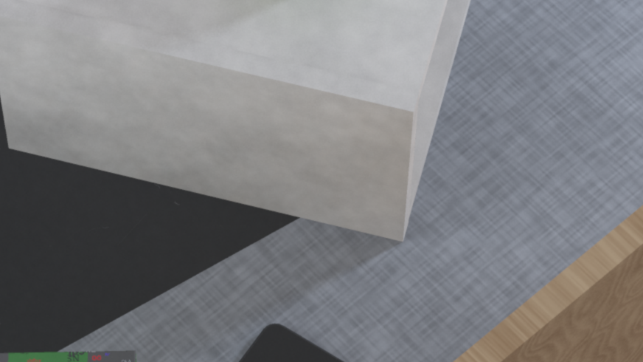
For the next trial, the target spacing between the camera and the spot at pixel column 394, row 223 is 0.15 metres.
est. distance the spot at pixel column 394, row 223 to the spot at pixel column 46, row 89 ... 0.28 metres.
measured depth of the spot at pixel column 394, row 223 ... 2.1 metres.
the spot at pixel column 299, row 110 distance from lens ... 1.99 metres.
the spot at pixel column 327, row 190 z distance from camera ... 2.08 metres.
